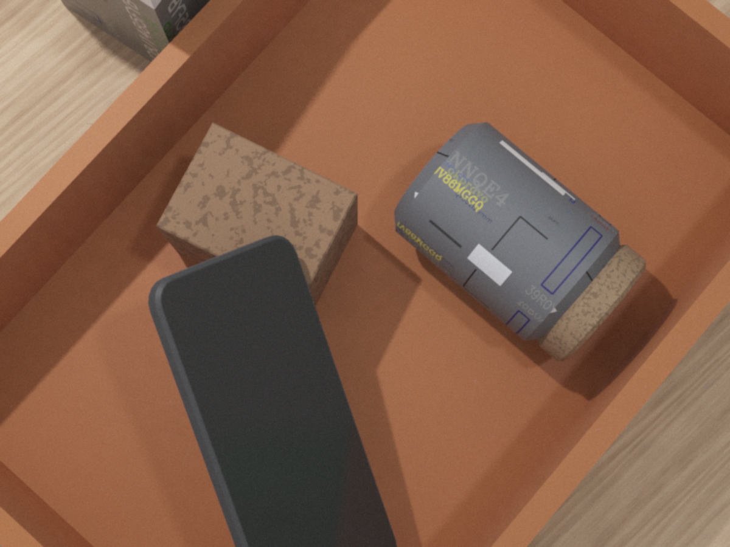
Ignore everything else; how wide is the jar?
about 6.5 centimeters

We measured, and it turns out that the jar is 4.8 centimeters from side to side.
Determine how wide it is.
4.8 centimeters

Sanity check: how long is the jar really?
about 7.7 centimeters

